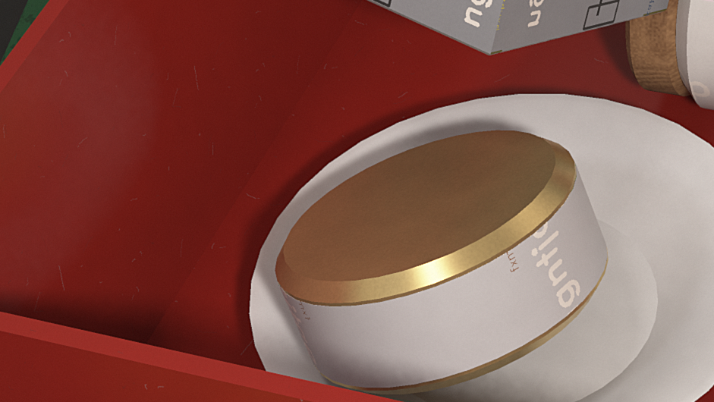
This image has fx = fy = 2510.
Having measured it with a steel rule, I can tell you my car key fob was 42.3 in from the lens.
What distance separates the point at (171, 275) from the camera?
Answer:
approx. 28.6 in
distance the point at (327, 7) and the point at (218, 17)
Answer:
approx. 2.9 in
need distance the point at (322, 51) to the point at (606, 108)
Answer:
approx. 4.2 in
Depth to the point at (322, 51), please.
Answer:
approx. 31.2 in
